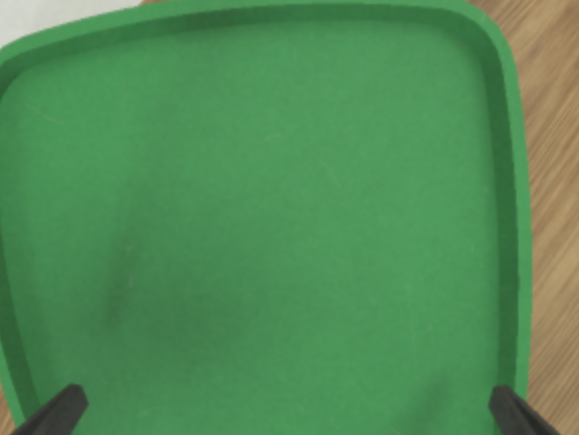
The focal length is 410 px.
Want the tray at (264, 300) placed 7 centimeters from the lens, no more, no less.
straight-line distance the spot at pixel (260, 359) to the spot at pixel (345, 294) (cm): 3
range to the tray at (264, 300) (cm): 11
